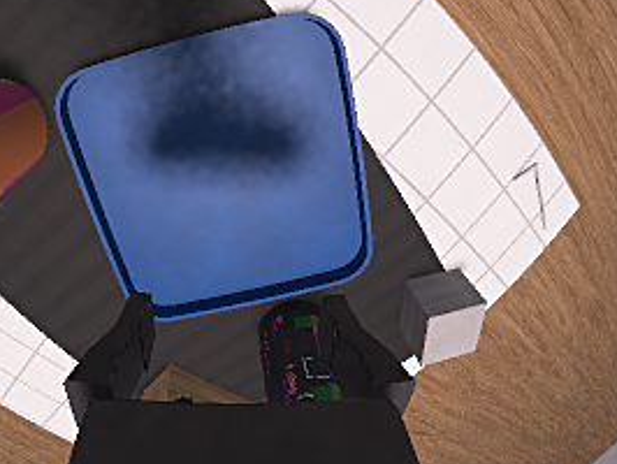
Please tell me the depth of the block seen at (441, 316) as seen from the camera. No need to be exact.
34 centimeters
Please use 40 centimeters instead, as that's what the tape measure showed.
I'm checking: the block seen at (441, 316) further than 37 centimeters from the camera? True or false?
true
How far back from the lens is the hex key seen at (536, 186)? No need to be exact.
44 centimeters
